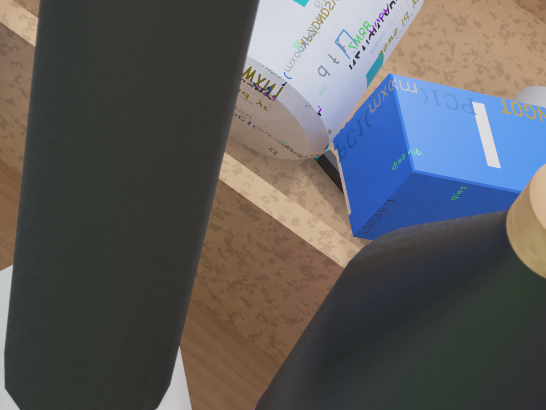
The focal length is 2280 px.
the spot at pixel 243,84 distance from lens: 92.8 centimeters.
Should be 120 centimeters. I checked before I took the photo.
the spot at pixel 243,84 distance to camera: 120 centimeters.
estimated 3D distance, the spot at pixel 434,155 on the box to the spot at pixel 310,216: 7 centimeters.
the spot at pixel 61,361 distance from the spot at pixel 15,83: 36.4 centimeters.
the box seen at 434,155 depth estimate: 114.7 centimeters.
